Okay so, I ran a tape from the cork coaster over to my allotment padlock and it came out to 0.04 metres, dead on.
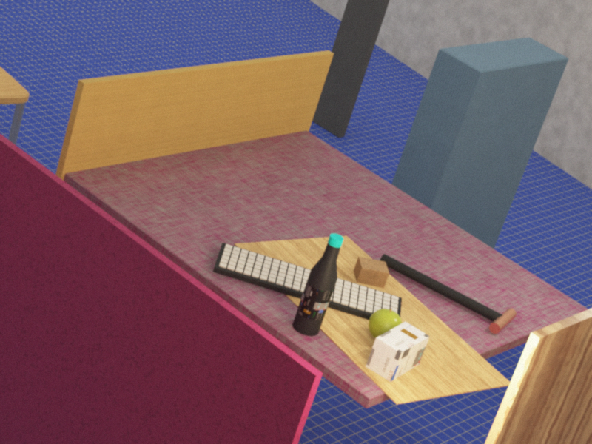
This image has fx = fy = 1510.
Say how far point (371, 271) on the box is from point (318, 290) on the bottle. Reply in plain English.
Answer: About 0.34 metres.
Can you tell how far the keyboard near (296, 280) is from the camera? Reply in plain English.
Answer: About 3.4 metres from the camera.
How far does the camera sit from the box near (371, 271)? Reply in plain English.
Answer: 3.51 metres or so.
